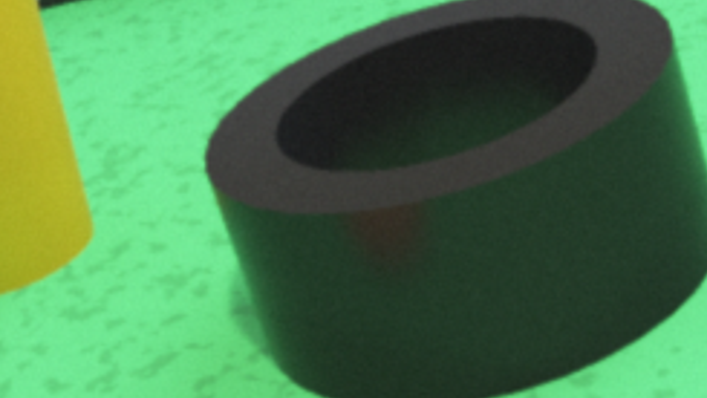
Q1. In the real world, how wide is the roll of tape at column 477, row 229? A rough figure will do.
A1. 10 cm

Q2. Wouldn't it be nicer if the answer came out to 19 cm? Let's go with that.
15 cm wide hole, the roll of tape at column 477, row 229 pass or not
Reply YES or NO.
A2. YES

